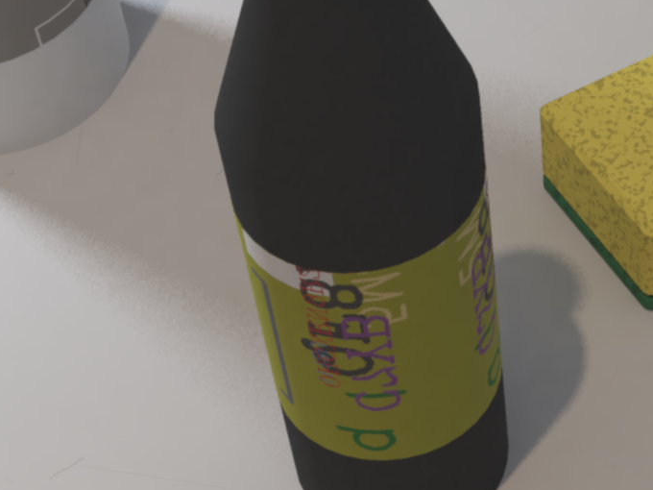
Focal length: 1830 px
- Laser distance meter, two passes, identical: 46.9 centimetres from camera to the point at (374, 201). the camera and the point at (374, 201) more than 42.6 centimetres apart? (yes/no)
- Yes
